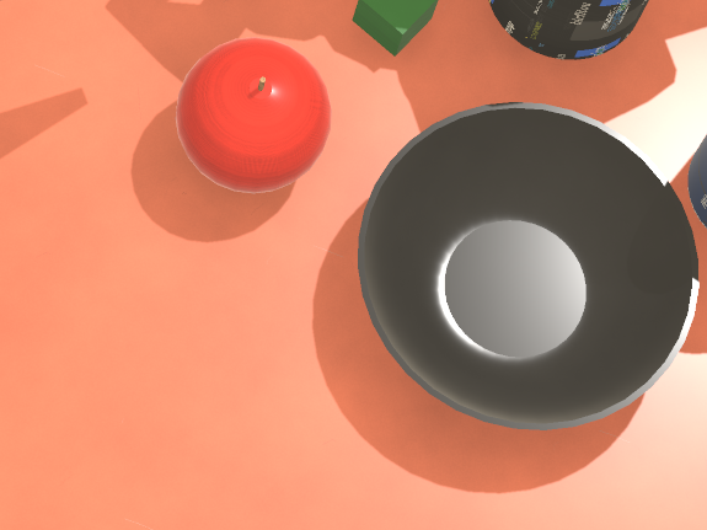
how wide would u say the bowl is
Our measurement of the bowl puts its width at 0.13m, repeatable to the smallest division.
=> 0.13m
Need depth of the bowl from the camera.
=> 1.22m
